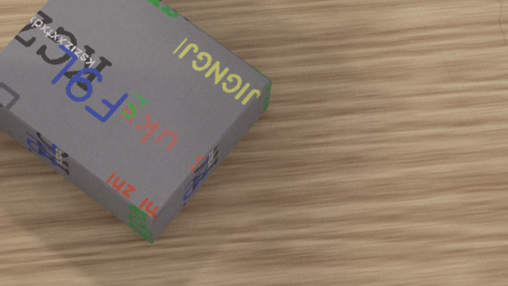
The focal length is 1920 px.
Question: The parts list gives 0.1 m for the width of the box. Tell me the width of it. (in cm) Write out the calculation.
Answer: Physical size ≈ 10.0 cm (your figure)
So the width is 10.0 cm.
